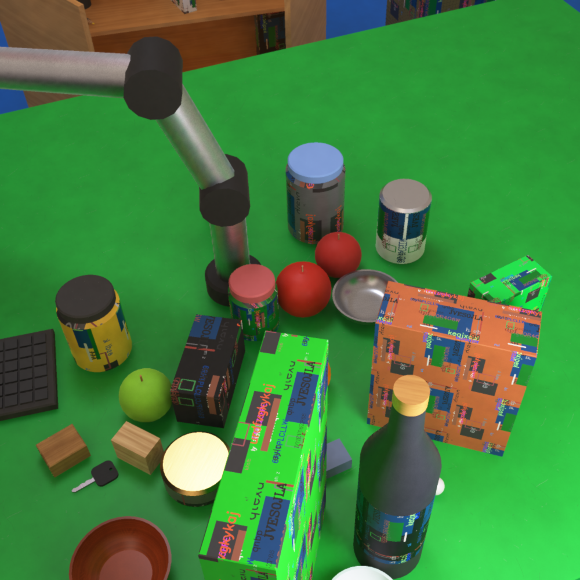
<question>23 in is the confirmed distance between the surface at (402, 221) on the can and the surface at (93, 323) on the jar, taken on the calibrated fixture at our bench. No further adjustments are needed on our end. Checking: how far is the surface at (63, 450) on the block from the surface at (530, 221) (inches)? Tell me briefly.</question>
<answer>40 in</answer>
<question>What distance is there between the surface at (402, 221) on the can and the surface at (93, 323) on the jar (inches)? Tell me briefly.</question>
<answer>23 in</answer>
